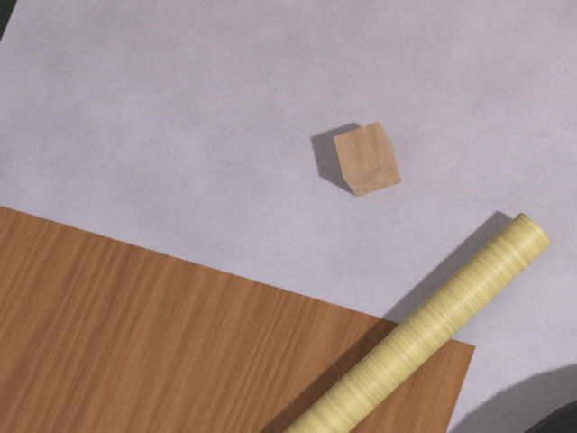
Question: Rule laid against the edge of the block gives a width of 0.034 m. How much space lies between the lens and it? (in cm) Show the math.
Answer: Physical size = 3.4 cm (given)
Opposite edges: (341, 167), (392, 151)
Apparent size = √((392 − 341)² + (167 − 151)²) = 53 px
Focal length ≈ 1080 px
Depth = focal length × physical size ÷ apparent size = 1080 × 3.4 ÷ 53 = 69.3 cm
